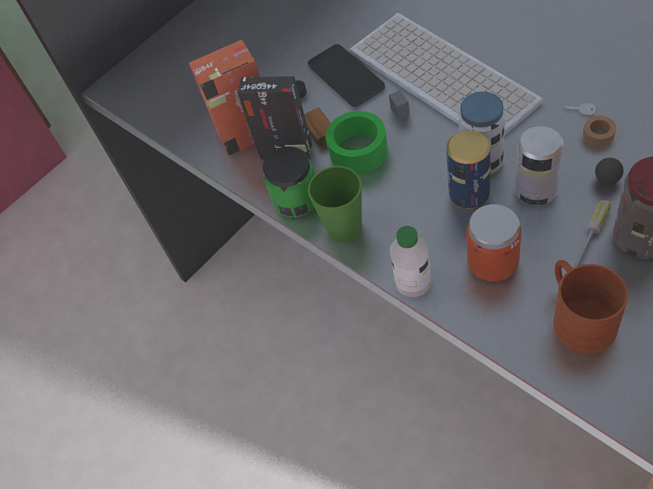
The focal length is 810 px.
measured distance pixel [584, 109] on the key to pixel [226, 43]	708 mm
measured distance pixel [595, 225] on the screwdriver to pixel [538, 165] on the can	132 mm
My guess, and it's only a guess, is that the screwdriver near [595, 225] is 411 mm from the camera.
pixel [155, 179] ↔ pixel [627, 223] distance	1120 mm
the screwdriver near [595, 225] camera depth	1223 mm
